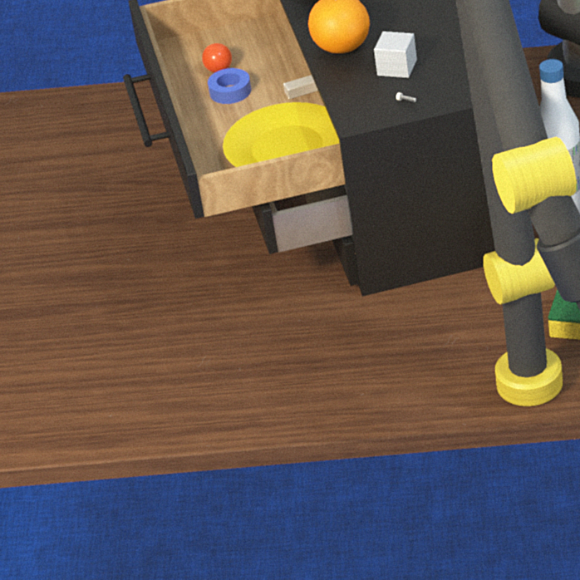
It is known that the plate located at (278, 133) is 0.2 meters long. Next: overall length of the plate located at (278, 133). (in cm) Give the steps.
Actual size = 20.0 cm (as stated)
There's nothing to calculate: the length is 20.0 cm.
